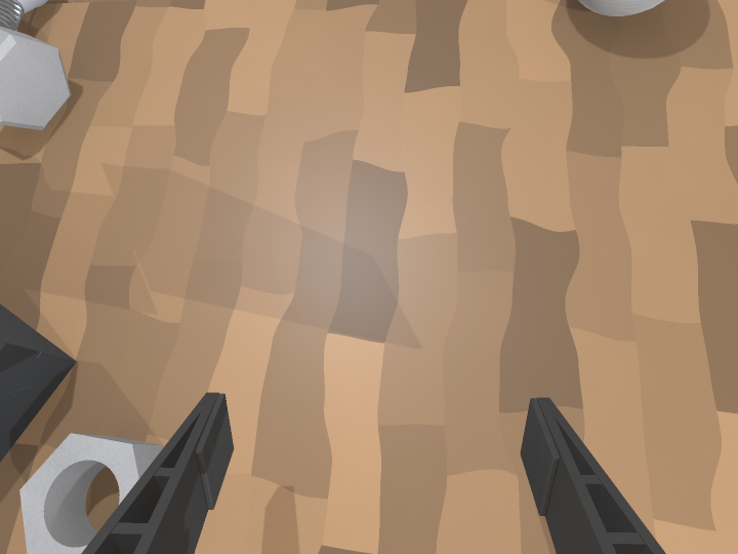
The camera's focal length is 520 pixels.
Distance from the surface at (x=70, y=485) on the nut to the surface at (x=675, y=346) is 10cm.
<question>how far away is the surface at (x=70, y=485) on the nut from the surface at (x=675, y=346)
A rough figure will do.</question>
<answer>10cm.</answer>
